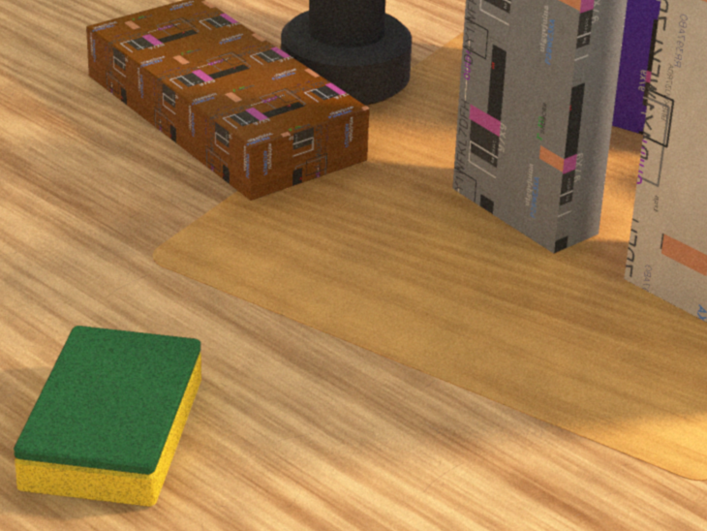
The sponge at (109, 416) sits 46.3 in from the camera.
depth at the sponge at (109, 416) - 46.3 in.
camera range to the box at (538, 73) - 53.6 in.
